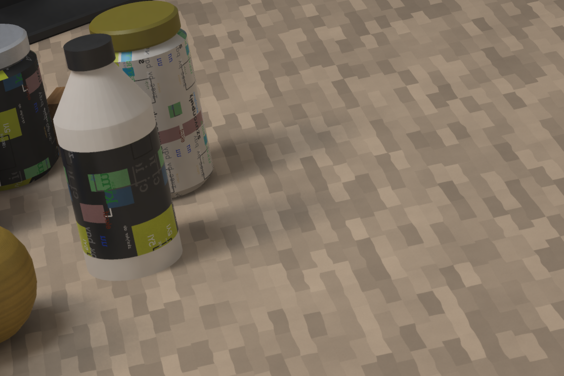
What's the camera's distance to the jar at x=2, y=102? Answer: roughly 1.47 metres
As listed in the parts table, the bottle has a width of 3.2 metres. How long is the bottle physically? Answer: roughly 0.15 metres
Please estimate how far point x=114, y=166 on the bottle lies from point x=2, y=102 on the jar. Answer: roughly 0.2 metres
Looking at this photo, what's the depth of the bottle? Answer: roughly 1.29 metres
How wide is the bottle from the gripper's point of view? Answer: About 0.06 metres, going by the photo. Is 3.2 metres a typo?
